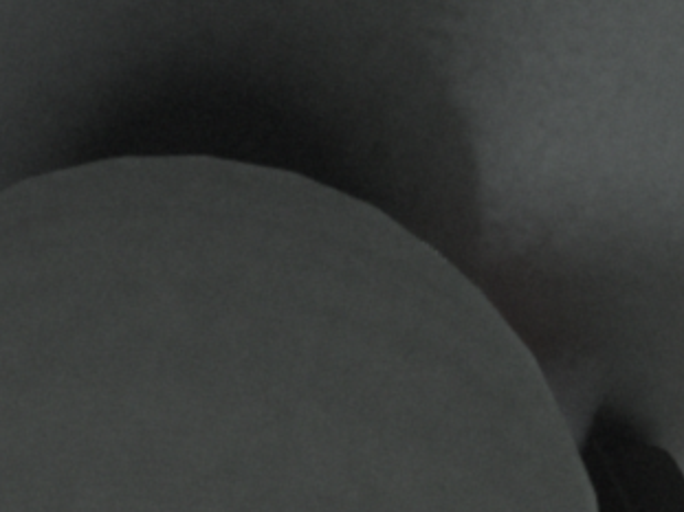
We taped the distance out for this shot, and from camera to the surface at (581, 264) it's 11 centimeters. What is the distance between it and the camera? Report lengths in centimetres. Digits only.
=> 11
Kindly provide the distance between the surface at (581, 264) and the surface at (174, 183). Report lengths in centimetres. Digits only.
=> 6.6
